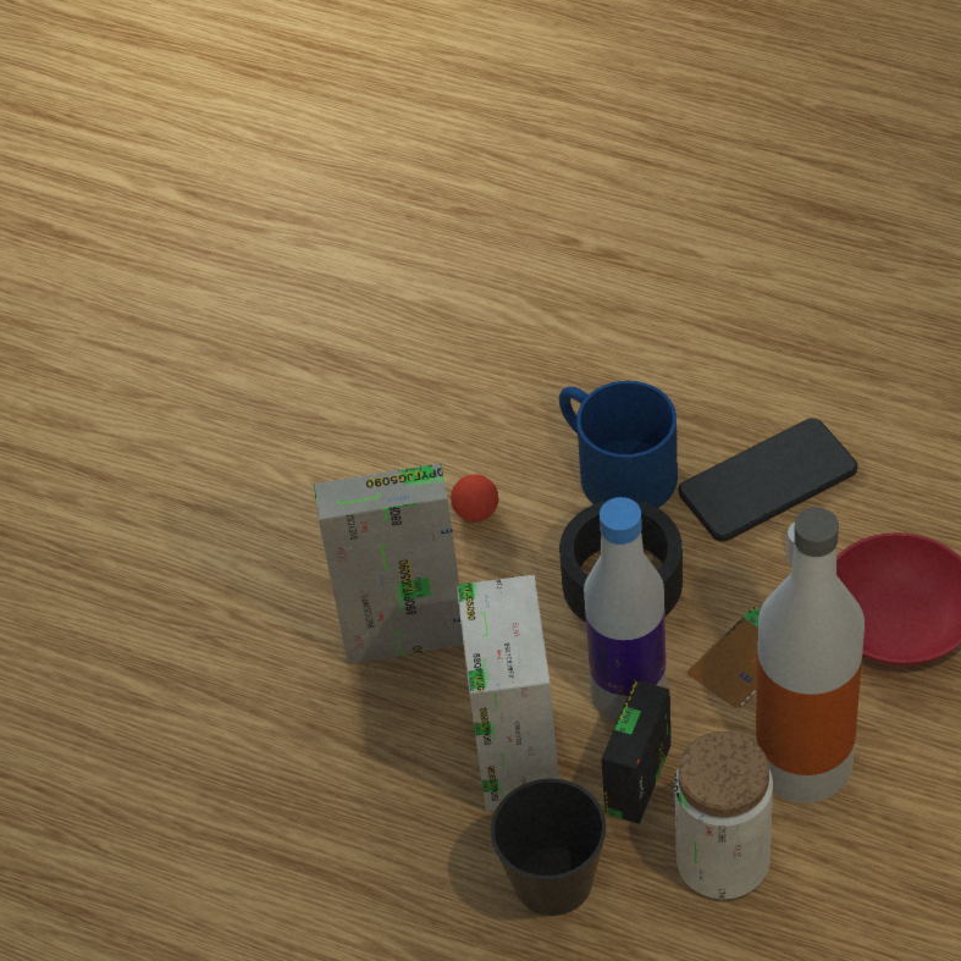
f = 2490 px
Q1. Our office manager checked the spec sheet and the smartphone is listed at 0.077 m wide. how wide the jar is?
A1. 0.07 m.

